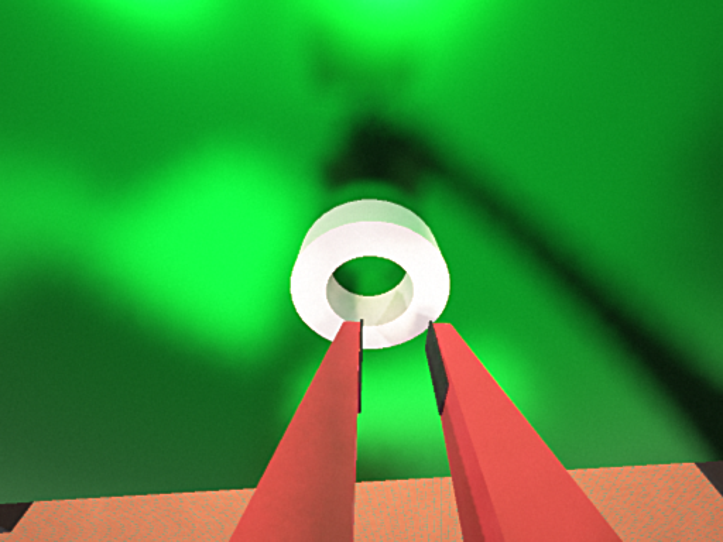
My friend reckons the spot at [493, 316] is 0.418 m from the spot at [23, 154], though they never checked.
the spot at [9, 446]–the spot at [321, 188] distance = 0.282 m
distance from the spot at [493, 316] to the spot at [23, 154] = 0.188 m
